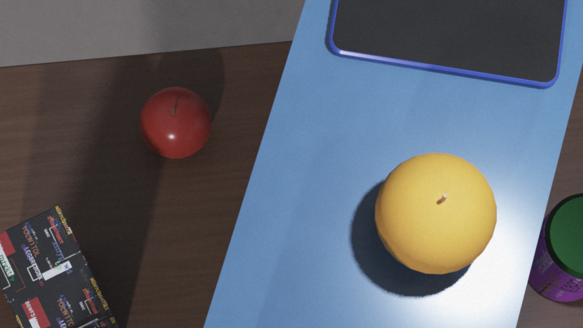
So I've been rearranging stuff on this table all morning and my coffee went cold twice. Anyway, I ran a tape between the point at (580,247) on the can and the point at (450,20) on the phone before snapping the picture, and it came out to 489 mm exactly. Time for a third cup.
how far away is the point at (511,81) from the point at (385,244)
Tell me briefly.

Straight line: 198 mm.

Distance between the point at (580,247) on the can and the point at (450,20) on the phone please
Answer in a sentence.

The answer is 489 mm.

